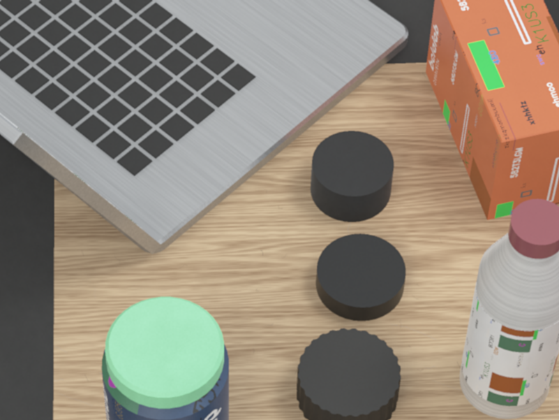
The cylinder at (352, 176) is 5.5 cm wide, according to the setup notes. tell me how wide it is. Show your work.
Real size = 5.5 cm (from the question)
Answer: 5.5 cm
